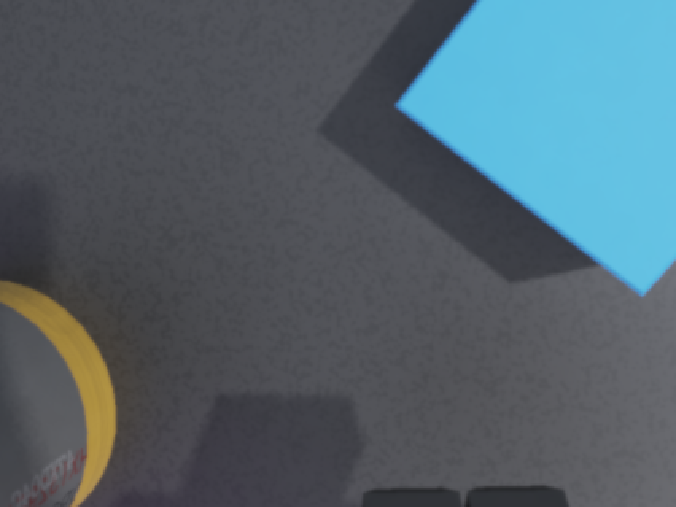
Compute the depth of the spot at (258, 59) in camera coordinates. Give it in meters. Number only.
0.182
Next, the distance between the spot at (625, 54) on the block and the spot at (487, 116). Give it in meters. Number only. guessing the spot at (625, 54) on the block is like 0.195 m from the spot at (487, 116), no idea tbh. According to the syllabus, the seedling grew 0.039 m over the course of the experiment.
0.023
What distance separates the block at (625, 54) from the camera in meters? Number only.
0.136
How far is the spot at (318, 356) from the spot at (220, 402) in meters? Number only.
0.025
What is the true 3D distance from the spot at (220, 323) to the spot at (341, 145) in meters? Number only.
0.048
